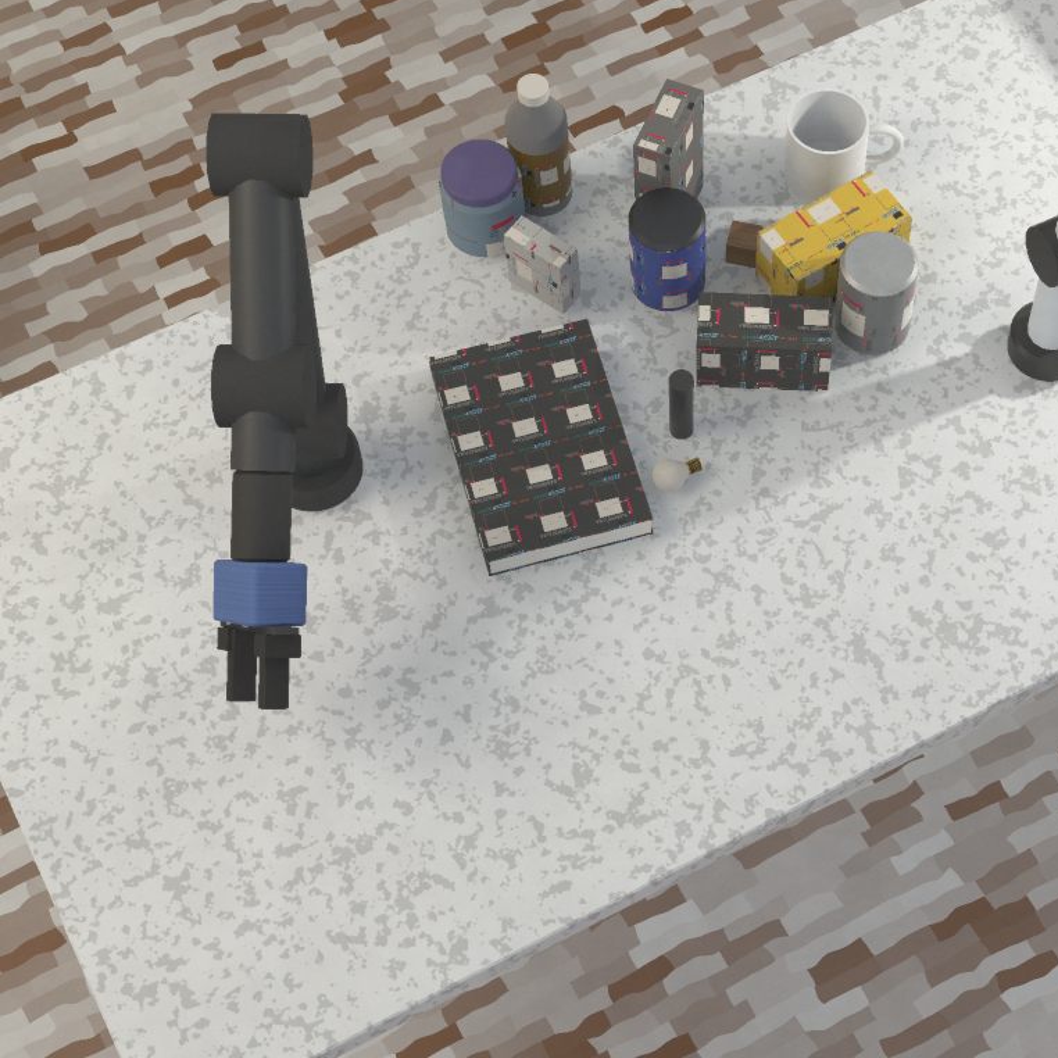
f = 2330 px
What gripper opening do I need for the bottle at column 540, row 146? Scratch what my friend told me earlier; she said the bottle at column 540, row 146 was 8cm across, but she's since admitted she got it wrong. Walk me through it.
Distance ≈ 225.4 cm
Endpoints: (509, 148), (568, 141)
Size in the image = √((568 - 509)² + (148 - 141)²) = 59 px
Actual size = distance · size in the image / focal length = 225.4 · 59 / 2330 = 5.7 cm
